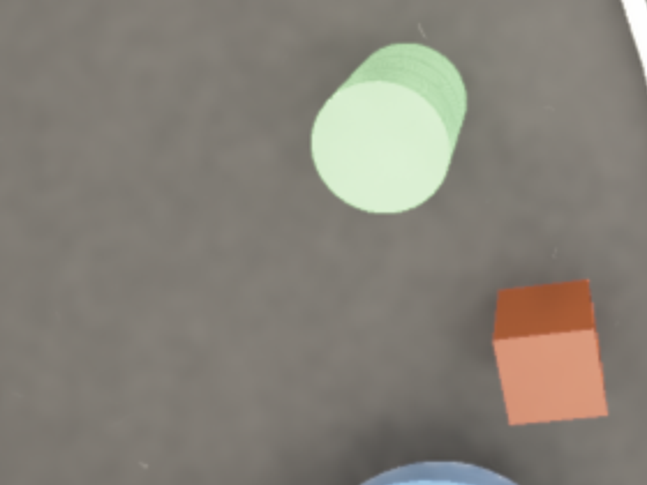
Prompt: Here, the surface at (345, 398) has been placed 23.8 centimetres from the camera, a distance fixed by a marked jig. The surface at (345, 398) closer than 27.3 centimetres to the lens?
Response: yep

